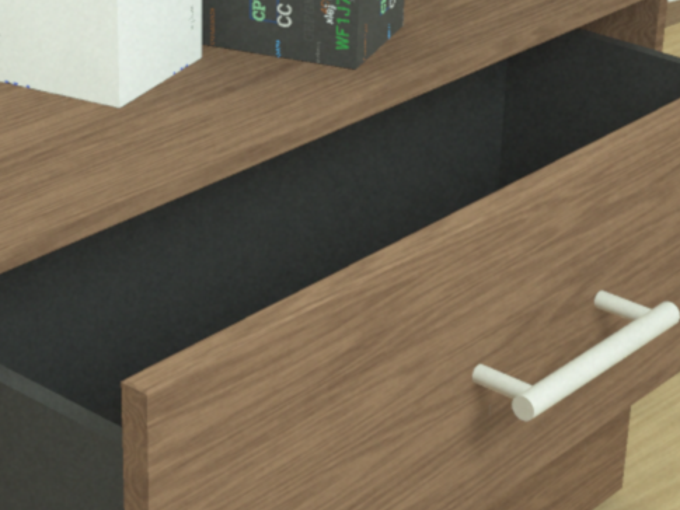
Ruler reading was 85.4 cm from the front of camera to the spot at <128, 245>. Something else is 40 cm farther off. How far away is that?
125.4 cm

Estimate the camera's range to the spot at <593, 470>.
about 106.9 cm

